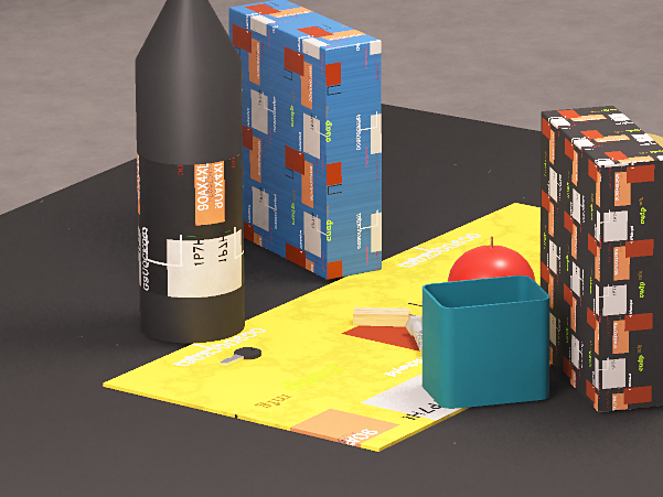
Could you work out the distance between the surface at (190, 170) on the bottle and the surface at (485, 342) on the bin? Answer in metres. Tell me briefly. I'd say 0.3 m.
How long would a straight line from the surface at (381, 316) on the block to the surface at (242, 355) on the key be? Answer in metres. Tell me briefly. About 0.14 m.
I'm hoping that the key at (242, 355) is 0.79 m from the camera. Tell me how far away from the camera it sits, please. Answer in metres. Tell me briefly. Depth: 4.24 m.
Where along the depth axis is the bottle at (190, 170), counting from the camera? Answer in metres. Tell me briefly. I'd say 4.23 m.
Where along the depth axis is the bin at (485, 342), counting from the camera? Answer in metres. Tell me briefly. Somewhere near 4.11 m.
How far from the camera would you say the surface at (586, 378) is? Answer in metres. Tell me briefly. The camera is 4.13 m from the surface at (586, 378).
